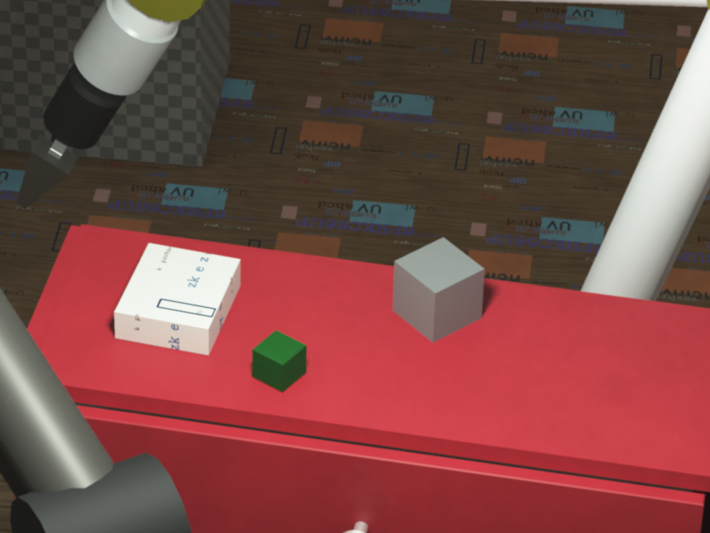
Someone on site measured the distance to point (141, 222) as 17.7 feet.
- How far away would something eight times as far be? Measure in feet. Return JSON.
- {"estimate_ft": 141.6}
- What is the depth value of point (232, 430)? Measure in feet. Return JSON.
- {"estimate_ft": 9.6}
